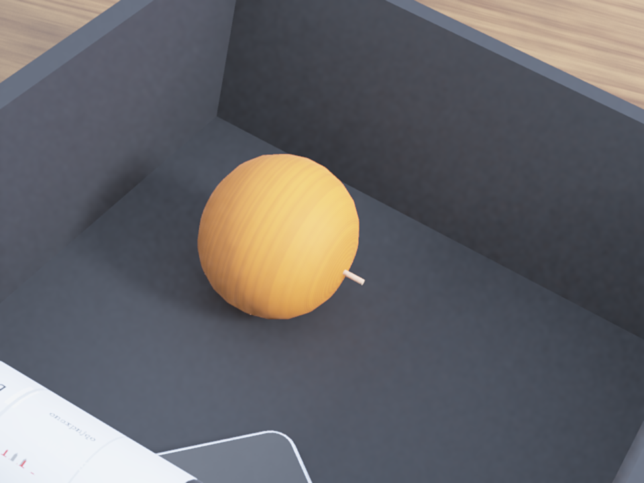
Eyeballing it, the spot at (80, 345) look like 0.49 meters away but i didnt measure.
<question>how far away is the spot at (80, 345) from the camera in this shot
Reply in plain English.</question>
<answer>Seen from the camera, the spot at (80, 345) lies at a depth of 0.596 meters.</answer>
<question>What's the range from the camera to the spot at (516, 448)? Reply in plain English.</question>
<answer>The distance from the camera to the spot at (516, 448) is 0.6 meters.</answer>
